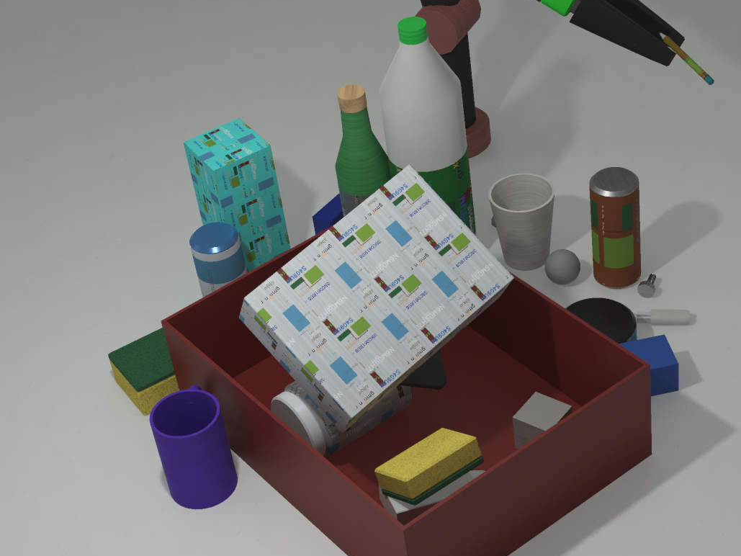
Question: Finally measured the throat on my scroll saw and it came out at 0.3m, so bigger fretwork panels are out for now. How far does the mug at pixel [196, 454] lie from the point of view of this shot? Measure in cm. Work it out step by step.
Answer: Real size: about 6.8 cm
Endpoints: (160, 458), (227, 438)
Apparent size = sqrt((227 - 160)^2 + (458 - 438)^2) = 70 px
Focal length: about 1650 px
Distance from the camera = focal length * real size / apparent size = 1650 * 6.8 / 70 = 160.3 cm
